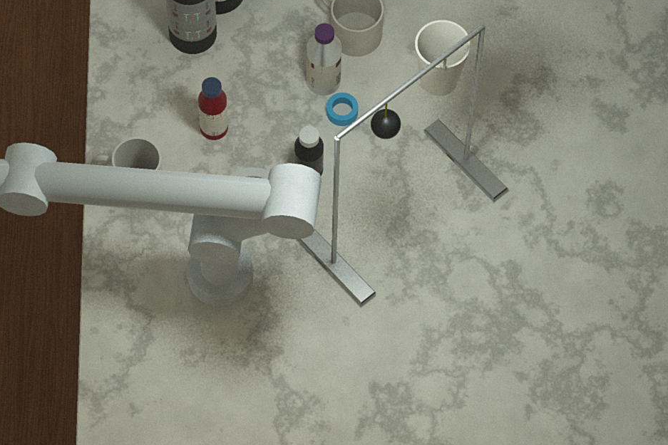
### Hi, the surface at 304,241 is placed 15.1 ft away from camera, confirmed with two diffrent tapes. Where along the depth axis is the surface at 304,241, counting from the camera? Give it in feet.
15.1 ft

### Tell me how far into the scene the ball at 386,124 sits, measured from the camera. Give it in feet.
13.9 ft

